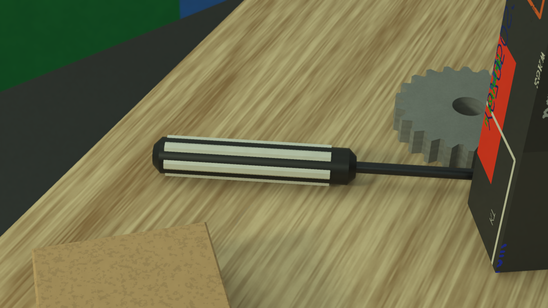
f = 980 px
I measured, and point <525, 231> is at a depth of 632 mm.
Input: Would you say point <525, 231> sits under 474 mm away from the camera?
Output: no
